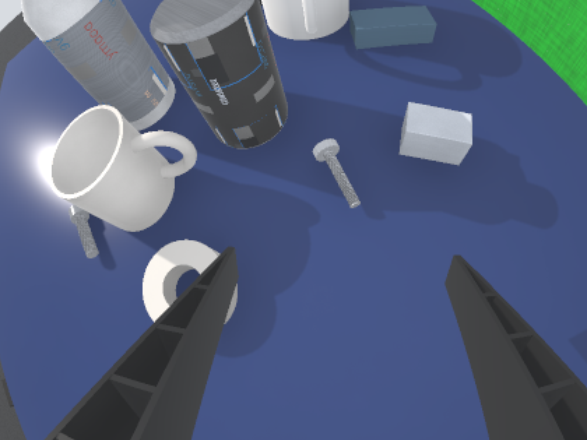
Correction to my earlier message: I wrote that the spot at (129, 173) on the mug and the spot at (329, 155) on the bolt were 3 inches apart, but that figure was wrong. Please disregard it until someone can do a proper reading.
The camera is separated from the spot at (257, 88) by 7 inches.
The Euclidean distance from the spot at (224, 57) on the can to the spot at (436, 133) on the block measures 6 inches.
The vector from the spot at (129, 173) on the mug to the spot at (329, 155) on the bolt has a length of 5 inches.
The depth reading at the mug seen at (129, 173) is 8 inches.
